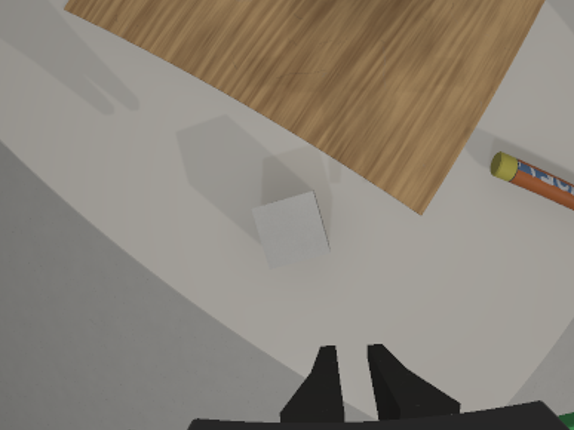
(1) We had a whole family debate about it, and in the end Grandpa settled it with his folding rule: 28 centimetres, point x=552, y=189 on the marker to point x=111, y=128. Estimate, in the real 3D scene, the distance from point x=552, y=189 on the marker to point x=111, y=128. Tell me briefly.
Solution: Going straight from point x=552, y=189 on the marker to point x=111, y=128 covers 28 centimetres.
